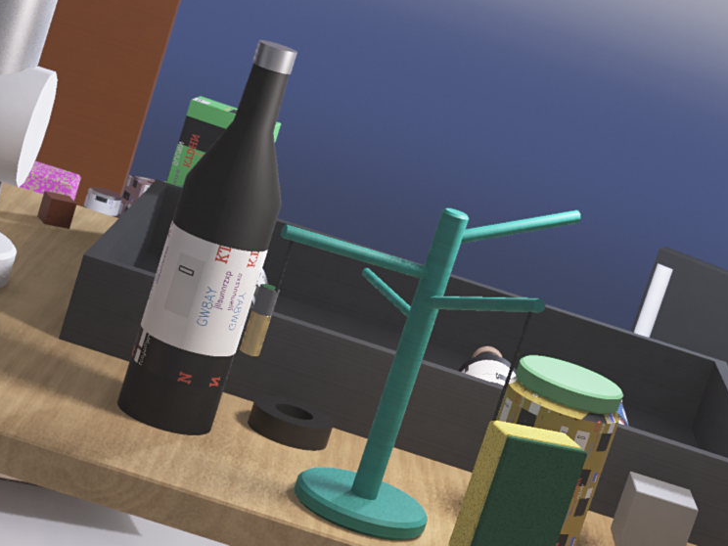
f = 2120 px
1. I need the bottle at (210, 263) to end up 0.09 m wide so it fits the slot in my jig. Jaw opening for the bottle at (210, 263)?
roughly 0.07 m
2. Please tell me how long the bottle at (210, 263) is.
roughly 0.3 m
